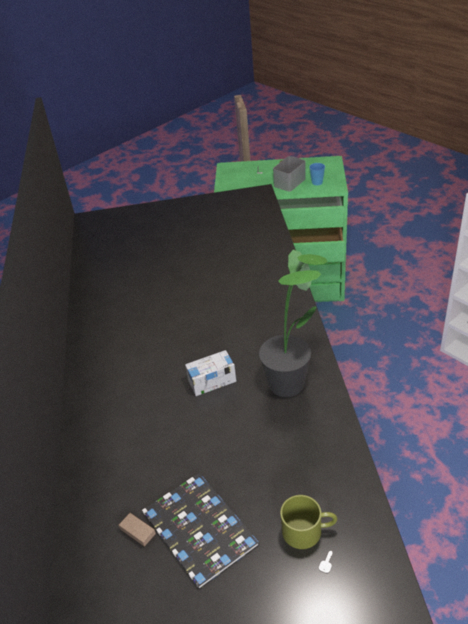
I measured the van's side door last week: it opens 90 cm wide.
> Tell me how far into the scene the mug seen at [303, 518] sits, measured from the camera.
The camera is separated from the mug seen at [303, 518] by 158 cm.
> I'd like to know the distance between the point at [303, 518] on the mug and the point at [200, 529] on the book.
The vector from the point at [303, 518] on the mug to the point at [200, 529] on the book has a length of 24 cm.
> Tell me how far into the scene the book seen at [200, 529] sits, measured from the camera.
The book seen at [200, 529] has a depth from the camera of 157 cm.
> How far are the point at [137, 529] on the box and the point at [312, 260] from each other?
Going straight from the point at [137, 529] on the box to the point at [312, 260] covers 76 cm.
